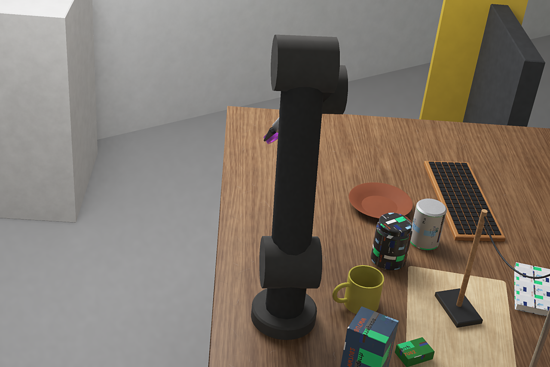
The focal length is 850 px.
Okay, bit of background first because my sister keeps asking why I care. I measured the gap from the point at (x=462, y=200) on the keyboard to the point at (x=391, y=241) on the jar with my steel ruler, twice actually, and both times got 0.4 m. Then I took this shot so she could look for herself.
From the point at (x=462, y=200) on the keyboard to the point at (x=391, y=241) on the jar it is 0.4 m.
